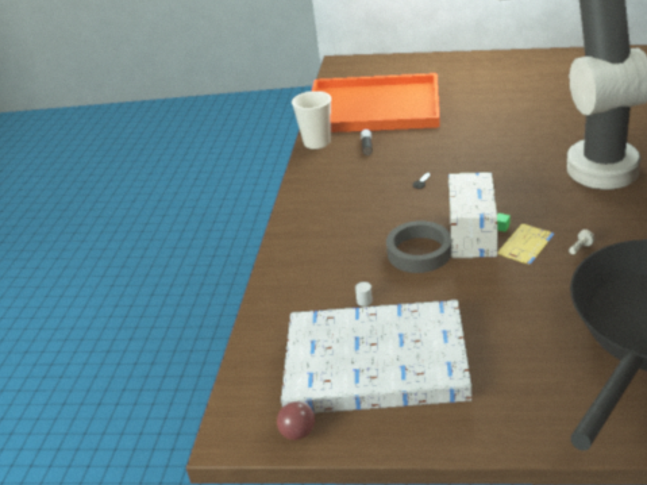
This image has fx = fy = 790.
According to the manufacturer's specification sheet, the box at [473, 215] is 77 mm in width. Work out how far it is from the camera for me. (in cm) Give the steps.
Real size = 7.7 cm (your figure)
Edge pixels: (450, 216), (496, 214)
Size in the image = √((496 - 450)² + (216 - 214)²) = 46 px
Depth = focal length × real size / size in the image = 790 × 7.7 / 46 = 132.2 cm
